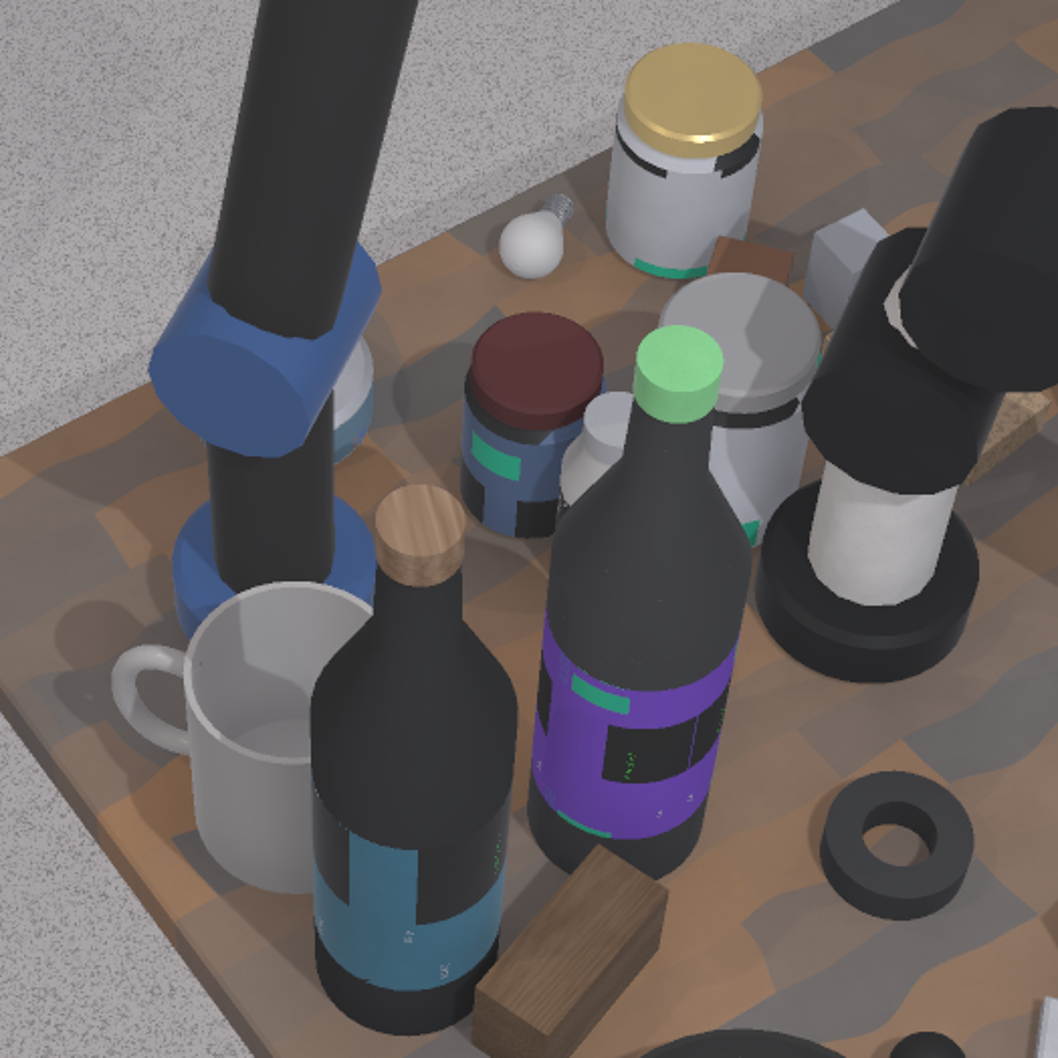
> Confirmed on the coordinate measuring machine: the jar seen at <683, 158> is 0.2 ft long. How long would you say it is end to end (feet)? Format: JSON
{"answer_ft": 0.2}
